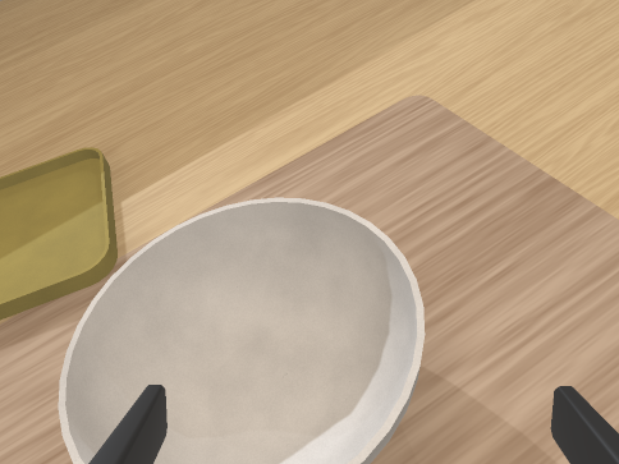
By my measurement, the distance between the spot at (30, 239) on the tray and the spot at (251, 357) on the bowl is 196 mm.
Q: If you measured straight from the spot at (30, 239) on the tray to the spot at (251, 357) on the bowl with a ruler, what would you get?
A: I get 196 mm.
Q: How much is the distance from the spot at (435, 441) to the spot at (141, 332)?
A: It comes to 148 mm.
